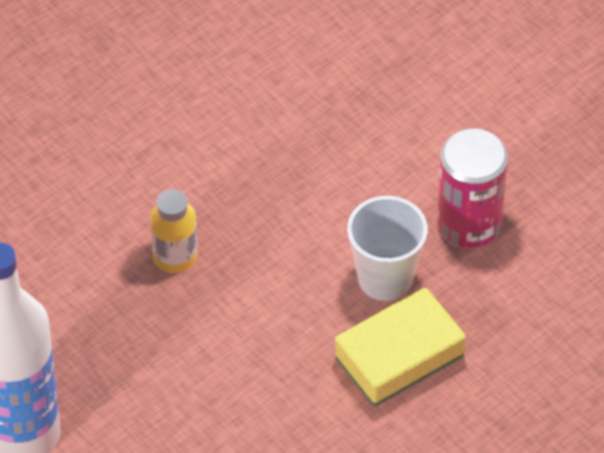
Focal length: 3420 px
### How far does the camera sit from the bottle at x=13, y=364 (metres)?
3.16

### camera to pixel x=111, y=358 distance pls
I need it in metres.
3.37

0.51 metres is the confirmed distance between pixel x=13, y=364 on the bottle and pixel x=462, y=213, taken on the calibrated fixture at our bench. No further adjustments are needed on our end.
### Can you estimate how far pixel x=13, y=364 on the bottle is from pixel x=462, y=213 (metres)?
0.51

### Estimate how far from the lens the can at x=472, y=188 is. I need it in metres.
3.37

